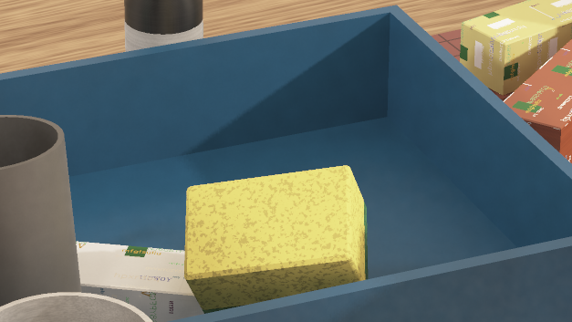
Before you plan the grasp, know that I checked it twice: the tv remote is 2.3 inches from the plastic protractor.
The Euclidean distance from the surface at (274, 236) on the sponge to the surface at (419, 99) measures 10.6 inches.
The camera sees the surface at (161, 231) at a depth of 55.2 inches.
